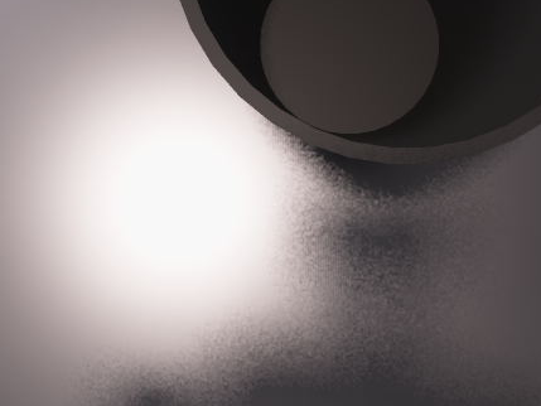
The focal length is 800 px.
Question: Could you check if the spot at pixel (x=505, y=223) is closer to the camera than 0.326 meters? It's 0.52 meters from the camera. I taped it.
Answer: no

